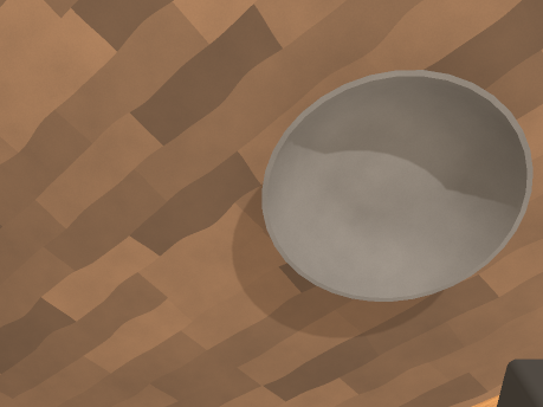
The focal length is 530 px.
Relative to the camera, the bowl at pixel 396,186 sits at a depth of 13.1 inches.
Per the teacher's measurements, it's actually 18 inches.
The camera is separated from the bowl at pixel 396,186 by 18 inches.
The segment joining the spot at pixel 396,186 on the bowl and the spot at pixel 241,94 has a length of 6 inches.
